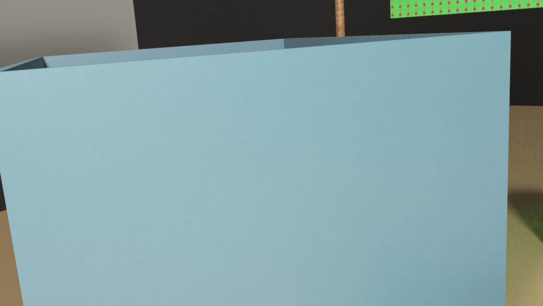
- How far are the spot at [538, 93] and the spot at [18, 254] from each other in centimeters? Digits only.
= 310.5
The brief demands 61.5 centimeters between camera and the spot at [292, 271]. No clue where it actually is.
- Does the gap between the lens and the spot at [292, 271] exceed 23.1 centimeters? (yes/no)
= Yes.
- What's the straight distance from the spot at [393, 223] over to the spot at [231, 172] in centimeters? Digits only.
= 11.1
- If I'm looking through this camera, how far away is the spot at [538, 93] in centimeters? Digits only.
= 295.6
